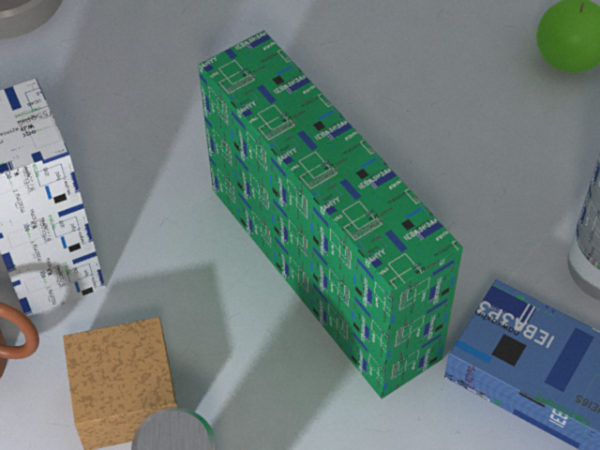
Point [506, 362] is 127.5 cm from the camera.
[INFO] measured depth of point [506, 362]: 127.5 cm
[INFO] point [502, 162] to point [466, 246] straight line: 12.7 cm
